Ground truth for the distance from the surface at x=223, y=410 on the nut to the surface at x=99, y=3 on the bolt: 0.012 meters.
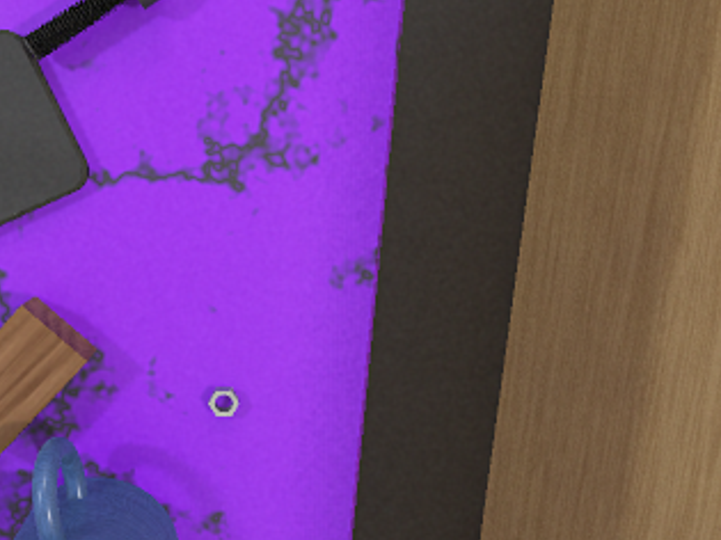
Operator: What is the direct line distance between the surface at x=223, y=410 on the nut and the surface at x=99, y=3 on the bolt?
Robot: That 0.012 meters doesn't fit this picture. I'd estimate 0.189 meters.
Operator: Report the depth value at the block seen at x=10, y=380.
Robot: 0.346 meters
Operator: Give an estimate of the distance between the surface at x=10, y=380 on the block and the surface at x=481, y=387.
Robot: 0.817 meters
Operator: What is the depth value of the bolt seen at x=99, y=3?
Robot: 0.337 meters
